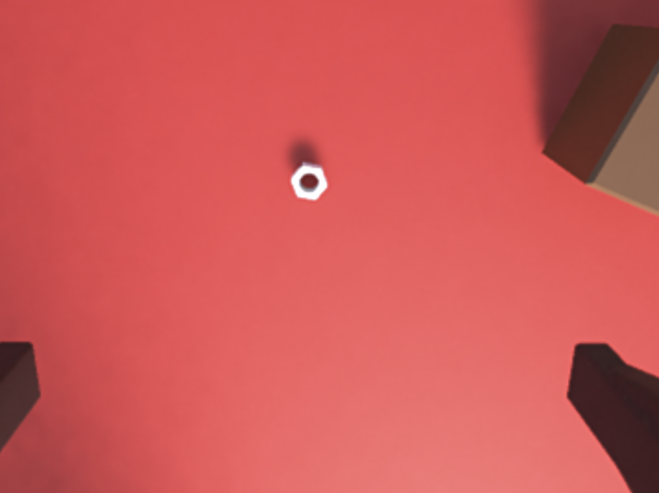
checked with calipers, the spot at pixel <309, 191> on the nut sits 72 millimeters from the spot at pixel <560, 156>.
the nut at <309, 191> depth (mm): 202
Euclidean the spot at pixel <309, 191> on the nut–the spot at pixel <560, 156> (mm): 72
